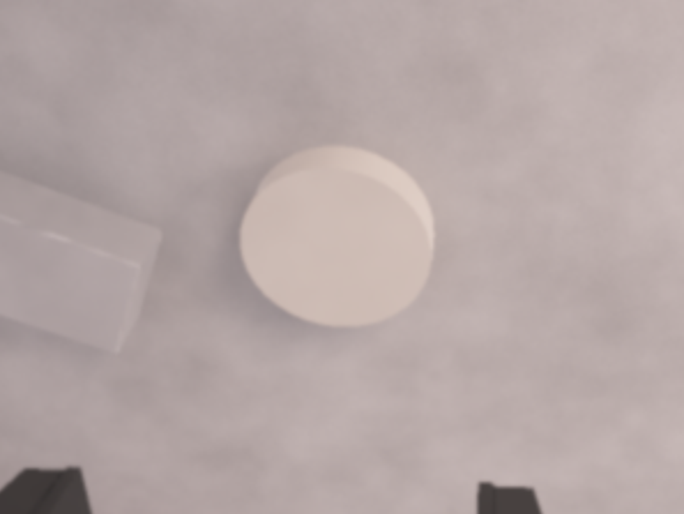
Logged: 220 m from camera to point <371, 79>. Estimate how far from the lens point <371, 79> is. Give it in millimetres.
About 218 millimetres, going by the photo. Is 220 m a typo?

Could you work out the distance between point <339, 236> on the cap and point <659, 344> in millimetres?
about 119 millimetres

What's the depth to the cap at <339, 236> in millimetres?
about 233 millimetres

